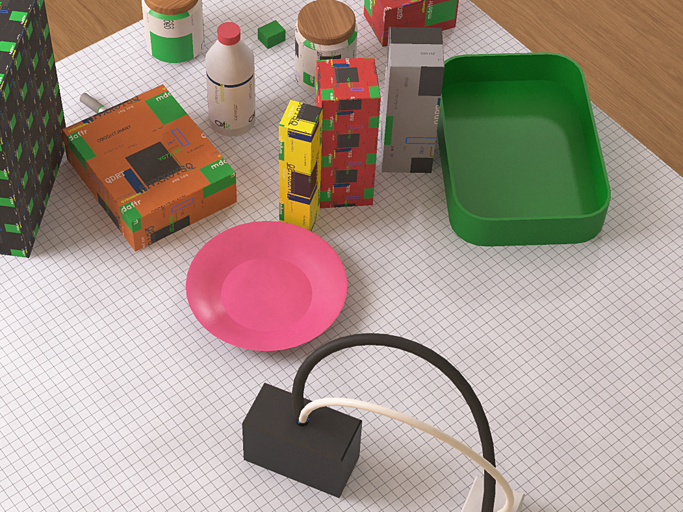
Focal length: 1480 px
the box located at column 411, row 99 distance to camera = 1.87 m
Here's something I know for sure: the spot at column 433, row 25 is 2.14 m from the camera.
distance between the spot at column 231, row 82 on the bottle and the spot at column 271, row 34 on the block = 0.2 m
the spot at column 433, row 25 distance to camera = 2.14 m
